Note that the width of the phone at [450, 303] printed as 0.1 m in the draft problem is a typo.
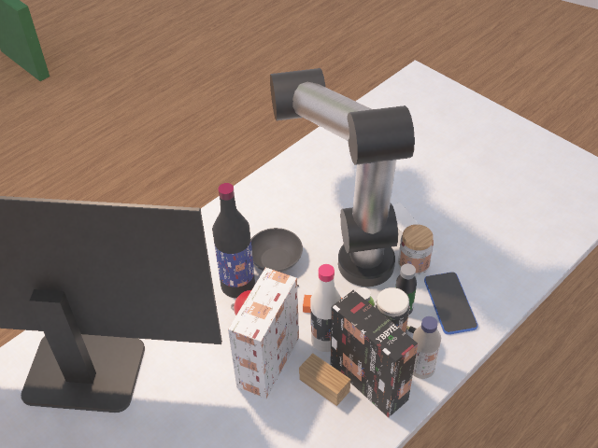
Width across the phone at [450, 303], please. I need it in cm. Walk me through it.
Depth ≈ 169.4 cm
Opposite edges: (434, 309), (466, 297)
Span in pixels = √((466 − 434)² + (309 − 297)²) = 34 px
Focal length ≈ 800 px
Real span = depth × span in pixels ÷ focal length = 169.4 × 34 ÷ 800 = 7.2 cm
